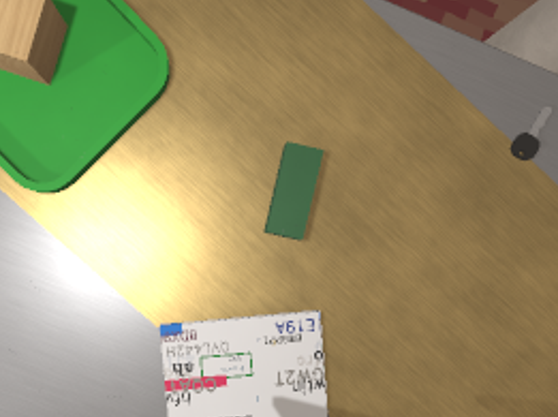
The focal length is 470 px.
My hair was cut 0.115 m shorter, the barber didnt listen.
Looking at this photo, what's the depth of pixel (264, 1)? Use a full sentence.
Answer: The distance from the camera to pixel (264, 1) is 0.389 m.
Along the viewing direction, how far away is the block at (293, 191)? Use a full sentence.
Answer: The z-distance from the camera to the block at (293, 191) is 0.362 m.
